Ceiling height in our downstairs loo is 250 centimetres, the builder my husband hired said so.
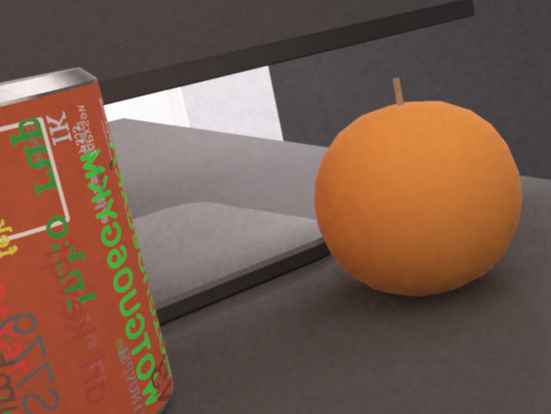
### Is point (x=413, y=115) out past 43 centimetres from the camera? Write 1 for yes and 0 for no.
0

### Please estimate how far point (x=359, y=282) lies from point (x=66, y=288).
14.7 centimetres

